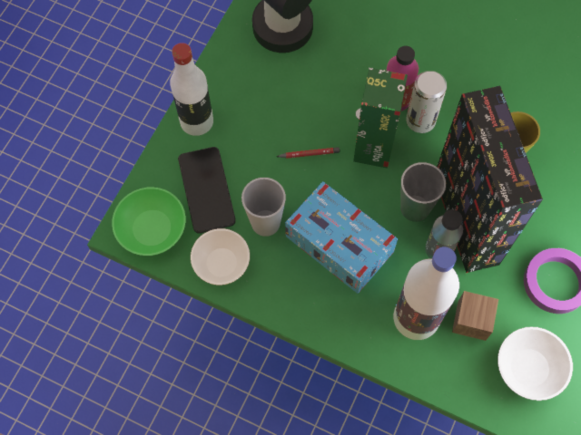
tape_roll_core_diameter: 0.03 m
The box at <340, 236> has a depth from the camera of 1.46 m.
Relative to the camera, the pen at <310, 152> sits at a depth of 1.58 m.
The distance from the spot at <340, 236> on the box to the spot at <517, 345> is 0.33 m.
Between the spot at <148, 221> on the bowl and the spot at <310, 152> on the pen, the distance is 0.3 m.
